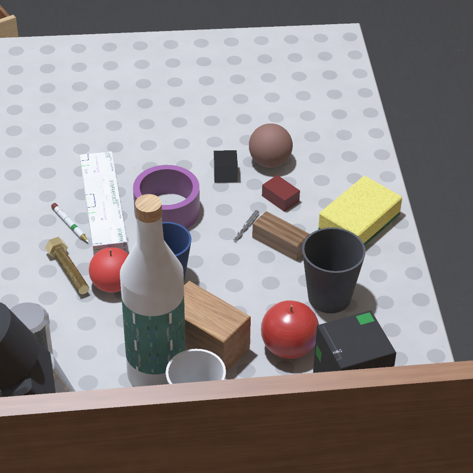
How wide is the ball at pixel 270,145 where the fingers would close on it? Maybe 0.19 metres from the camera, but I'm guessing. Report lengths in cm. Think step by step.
Depth ≈ 197.8 cm
Endpoints: (248, 145), (292, 145)
Size in pixels = 292 - 248 = 44 px
Focal length ≈ 1320 px
Real size = depth * size in pixels / focal length = 197.8 * 44 / 1320 = 6.6 cm
